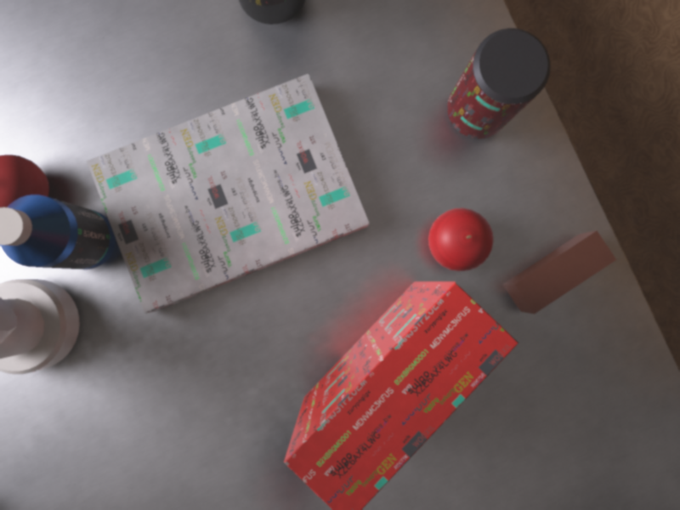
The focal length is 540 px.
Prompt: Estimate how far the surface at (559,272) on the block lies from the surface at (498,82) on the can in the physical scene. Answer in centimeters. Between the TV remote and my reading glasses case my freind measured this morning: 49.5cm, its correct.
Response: 19.6cm.

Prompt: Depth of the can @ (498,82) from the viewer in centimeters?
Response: 45.9cm.

